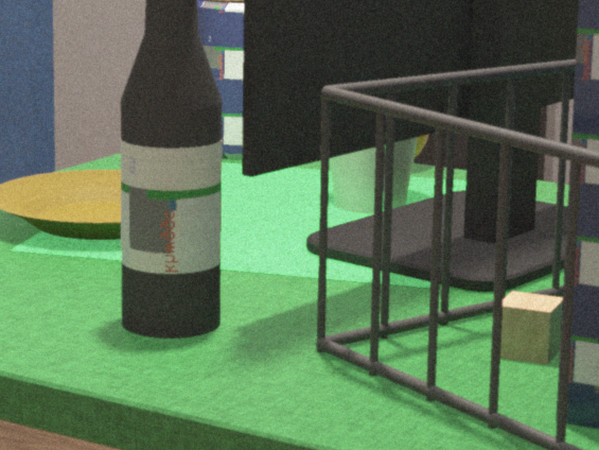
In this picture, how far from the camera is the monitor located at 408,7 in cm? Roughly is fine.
113 centimeters
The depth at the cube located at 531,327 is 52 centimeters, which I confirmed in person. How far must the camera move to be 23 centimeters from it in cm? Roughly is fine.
29 centimeters
